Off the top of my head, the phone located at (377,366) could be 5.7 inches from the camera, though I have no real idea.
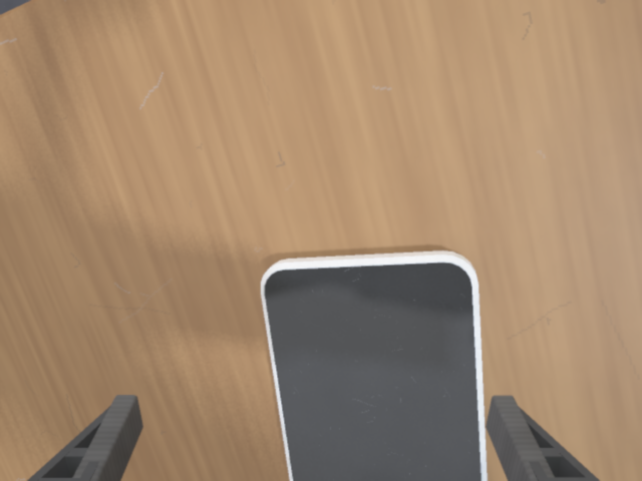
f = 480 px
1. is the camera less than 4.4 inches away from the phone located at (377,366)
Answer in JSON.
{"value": false}
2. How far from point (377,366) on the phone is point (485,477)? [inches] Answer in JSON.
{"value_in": 2.2}
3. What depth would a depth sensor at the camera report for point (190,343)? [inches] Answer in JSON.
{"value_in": 7.8}
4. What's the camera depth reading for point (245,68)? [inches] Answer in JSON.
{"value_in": 6.5}
